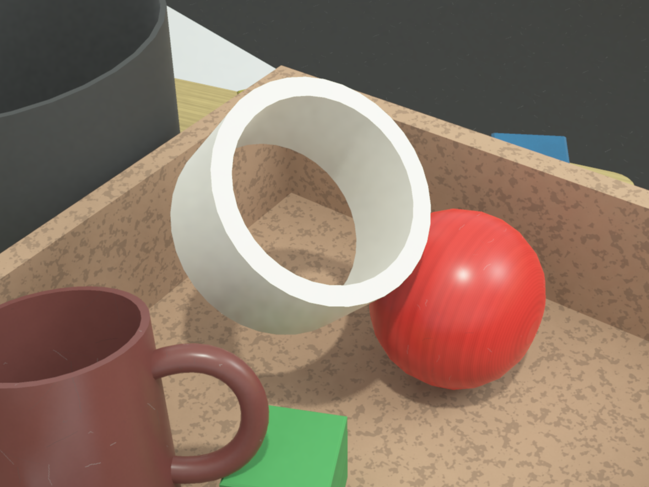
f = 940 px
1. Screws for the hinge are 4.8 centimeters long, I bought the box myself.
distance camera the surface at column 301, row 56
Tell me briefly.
Roughly 260.6 centimeters from the viewpoint.
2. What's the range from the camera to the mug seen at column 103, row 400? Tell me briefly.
Looks like 29.6 centimeters.
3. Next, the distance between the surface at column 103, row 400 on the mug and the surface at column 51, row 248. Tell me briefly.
Somewhere around 11.5 centimeters.
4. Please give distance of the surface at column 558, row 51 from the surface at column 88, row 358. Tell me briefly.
approx 243.1 centimeters
